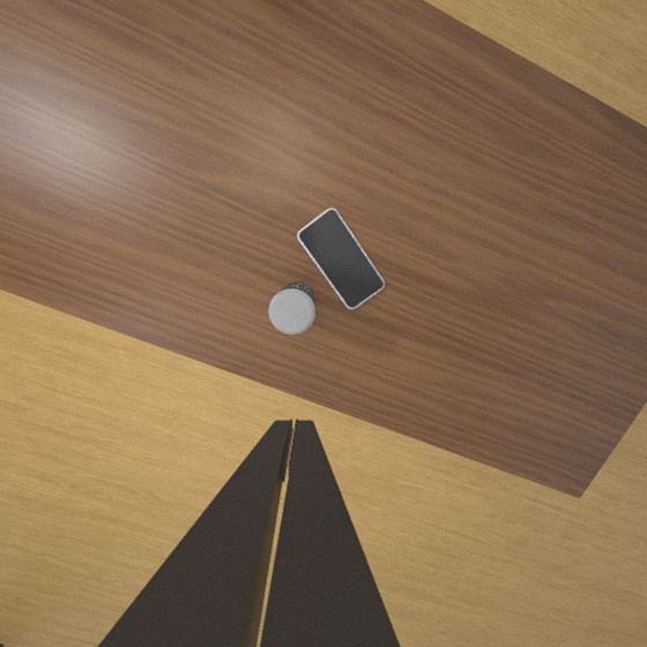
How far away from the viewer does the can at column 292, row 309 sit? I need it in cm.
32 centimeters
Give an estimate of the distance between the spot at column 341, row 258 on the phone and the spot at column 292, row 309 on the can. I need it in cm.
15.3 centimeters
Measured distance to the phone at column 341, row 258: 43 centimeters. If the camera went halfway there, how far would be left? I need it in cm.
21.5 centimeters
